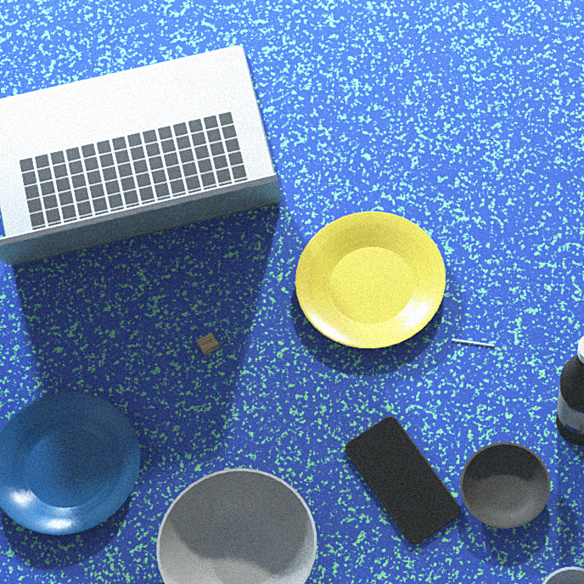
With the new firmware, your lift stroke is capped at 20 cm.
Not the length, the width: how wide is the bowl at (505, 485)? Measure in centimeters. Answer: 10
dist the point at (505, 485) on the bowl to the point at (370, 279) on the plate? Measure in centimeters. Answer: 30
